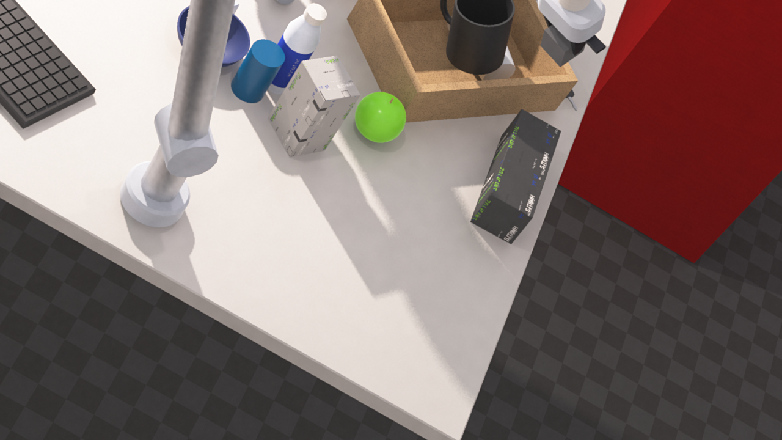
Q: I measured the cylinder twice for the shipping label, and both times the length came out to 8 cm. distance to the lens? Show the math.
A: Actual span: about 8.0 cm (from the question)
Edge pixels: (241, 99), (274, 42)
Span in pixels = sqrt((274 - 241)^2 + (99 - 42)^2) = 66 px
Focal length: about 1960 px
Distance from the camera = focal length * actual span / span in pixels = 1960 * 8.0 / 66 = 237.6 cm
